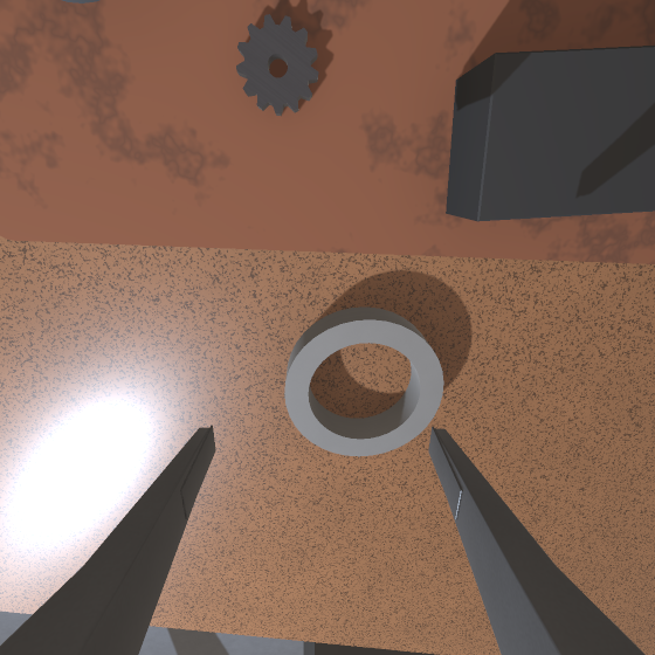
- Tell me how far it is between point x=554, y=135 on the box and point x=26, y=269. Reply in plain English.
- About 0.303 m.
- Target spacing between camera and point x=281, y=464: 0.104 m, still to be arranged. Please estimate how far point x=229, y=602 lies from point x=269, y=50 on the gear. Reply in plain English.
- Approximately 0.456 m.
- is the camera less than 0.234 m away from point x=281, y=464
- no
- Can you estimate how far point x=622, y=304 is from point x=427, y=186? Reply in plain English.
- Just about 0.166 m.
